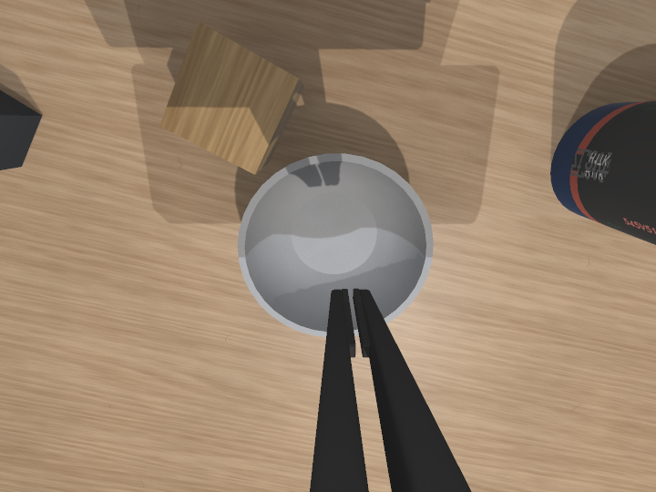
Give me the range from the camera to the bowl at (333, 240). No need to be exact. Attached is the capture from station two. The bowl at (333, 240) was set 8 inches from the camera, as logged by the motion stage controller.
8 inches.

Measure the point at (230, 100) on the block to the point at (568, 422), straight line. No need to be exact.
11 inches.

